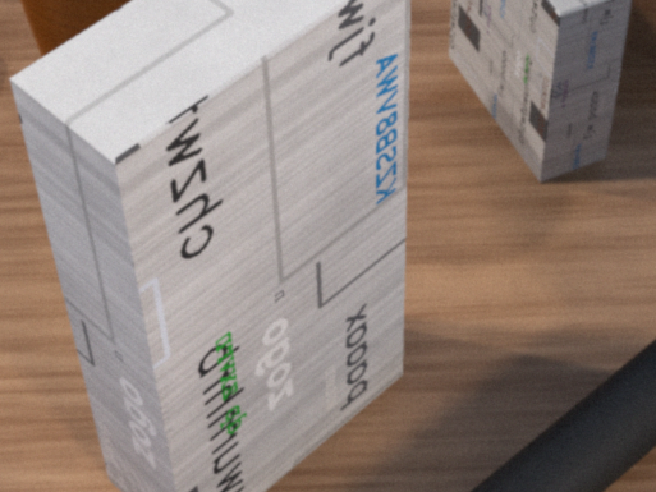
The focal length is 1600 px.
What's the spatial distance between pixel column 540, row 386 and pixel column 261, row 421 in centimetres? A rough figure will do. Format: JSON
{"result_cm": 10}
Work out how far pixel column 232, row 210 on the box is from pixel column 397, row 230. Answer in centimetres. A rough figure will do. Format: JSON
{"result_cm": 8}
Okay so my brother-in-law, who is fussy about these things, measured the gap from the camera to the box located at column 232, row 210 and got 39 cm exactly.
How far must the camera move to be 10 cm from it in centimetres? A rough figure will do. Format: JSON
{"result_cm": 29}
